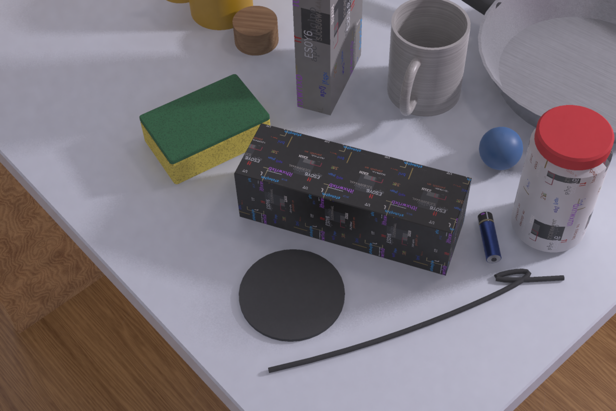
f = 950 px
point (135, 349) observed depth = 176.3 centimeters.
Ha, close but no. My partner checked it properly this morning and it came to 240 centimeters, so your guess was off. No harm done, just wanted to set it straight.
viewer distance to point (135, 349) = 240 centimeters.
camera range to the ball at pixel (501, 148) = 124.3 centimeters.
